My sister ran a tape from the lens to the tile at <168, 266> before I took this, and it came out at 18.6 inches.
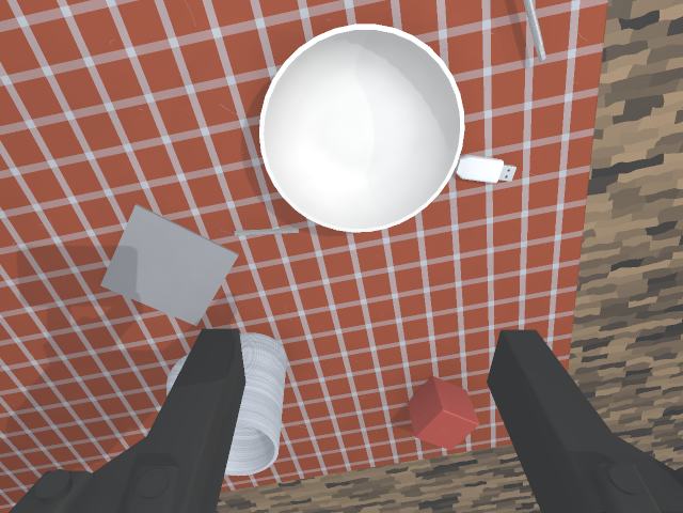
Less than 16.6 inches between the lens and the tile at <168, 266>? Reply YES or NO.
NO
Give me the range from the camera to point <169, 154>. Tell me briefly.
The range from the camera to point <169, 154> is 16.3 inches.
